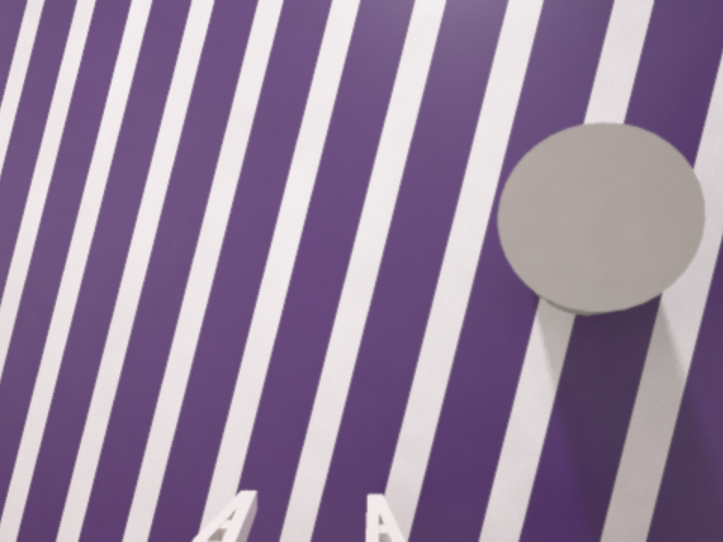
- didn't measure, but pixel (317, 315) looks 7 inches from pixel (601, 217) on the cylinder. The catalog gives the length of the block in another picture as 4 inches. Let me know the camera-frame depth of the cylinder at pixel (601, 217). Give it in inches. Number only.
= 3
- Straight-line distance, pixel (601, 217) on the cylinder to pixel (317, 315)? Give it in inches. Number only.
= 4
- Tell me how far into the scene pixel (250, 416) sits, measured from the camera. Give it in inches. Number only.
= 6
